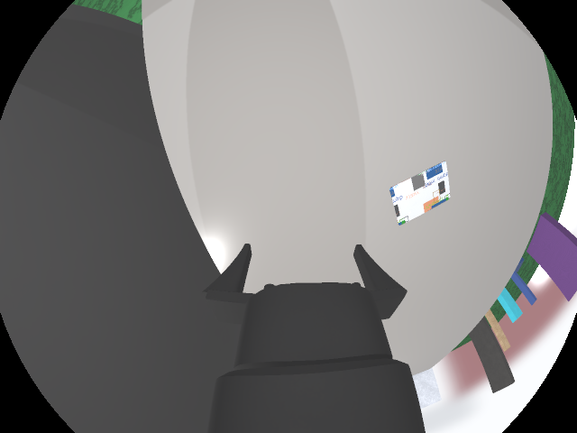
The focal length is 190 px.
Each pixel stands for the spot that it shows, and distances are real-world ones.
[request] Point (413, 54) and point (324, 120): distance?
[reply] 0.13 metres
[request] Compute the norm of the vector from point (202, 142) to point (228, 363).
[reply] 0.713 metres
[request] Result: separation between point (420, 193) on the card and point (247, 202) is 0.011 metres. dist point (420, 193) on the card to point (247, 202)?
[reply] It looks closer to 0.2 metres, so I'd double-check that 0.011 metres.
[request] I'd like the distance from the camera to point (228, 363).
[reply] 0.516 metres
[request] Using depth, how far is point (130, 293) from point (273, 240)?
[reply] 0.331 metres
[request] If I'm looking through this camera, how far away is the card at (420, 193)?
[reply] 0.183 metres
